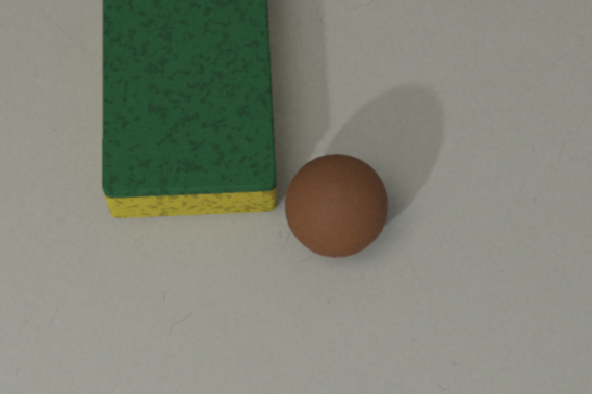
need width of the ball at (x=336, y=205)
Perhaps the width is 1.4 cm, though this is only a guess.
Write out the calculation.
Depth ≈ 49.5 cm
Edge pixels: (285, 205), (387, 205)
Apparent size = 387 − 285 = 102 px
Focal length ≈ 1310 px
Physical size = depth × apparent size ÷ focal length = 49.5 × 102 ÷ 1310 = 3.9 cm
